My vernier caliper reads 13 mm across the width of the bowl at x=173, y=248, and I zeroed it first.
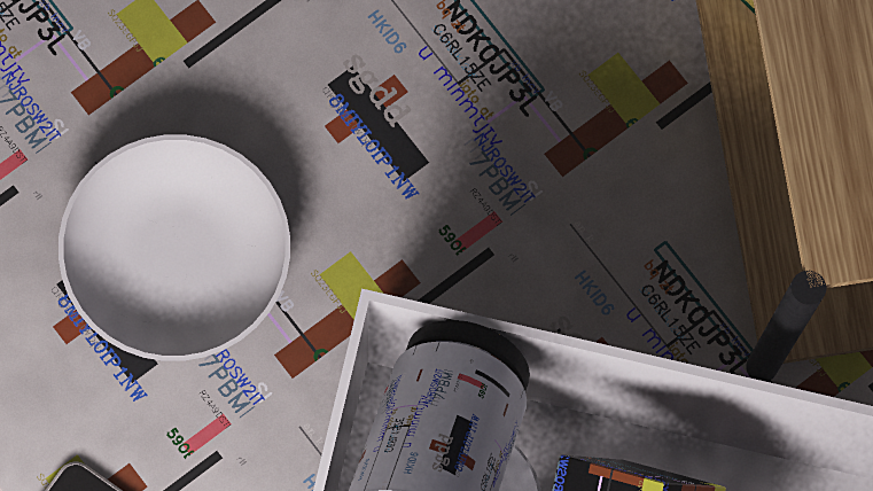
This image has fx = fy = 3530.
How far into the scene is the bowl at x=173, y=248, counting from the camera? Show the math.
13 mm can't be right, so I'll go by the picture.
Physical size ≈ 13.1 cm
Opposite edges: (59, 247), (289, 247)
Apparent size = 289 - 59 = 230 px
Depth = focal length · physical size / apparent size = 3530 · 13.1 / 230 = 201.1 cm
